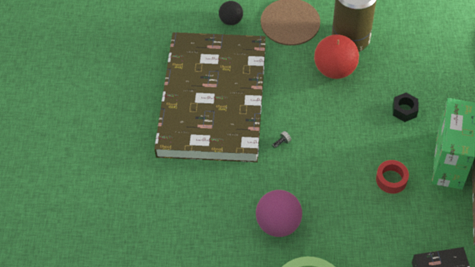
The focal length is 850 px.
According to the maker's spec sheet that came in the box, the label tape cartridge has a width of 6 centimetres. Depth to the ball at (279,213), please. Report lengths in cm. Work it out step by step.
Physical size ≈ 6.5 cm
Opposite edges: (258, 223), (299, 203)
Size in pixels = √((299 - 258)² + (223 - 203)²) = 46 px
Depth = focal length · physical size / size in pixels = 850 · 6.5 / 46 = 120.1 cm
